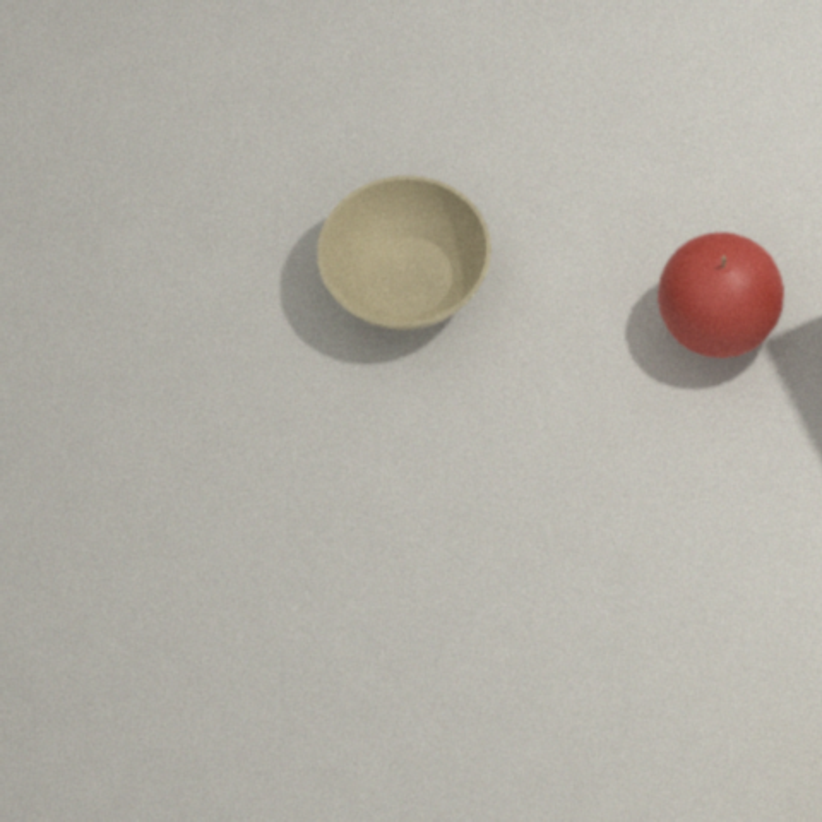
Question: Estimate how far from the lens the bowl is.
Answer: about 1.8 m

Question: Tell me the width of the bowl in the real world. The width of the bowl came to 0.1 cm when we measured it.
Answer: I think there's been a mix-up: it looks like 0.1 m, not 0.1 cm.

